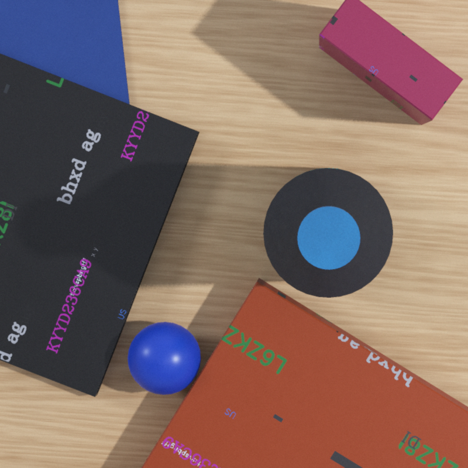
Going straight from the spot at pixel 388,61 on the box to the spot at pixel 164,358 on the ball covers 215 mm.
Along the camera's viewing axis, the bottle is 714 mm out.
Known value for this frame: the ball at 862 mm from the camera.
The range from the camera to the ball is 862 mm.
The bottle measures 66 mm across.
